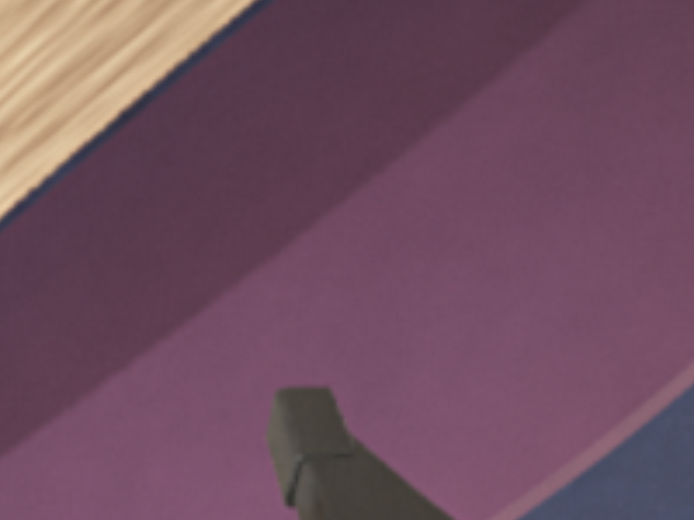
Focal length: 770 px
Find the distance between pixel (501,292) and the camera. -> Around 61.8 cm
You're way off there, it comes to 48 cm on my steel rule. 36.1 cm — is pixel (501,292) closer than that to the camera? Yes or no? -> No
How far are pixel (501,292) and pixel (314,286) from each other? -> Around 15.9 cm
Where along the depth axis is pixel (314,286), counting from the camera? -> Around 58.2 cm
